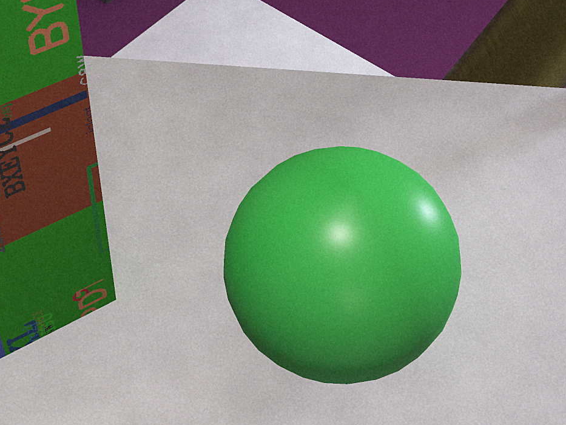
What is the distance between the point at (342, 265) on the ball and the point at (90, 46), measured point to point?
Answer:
185.4 cm
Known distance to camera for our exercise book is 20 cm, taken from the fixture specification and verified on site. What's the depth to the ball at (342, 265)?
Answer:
27.8 cm
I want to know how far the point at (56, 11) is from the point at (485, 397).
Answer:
18.4 cm
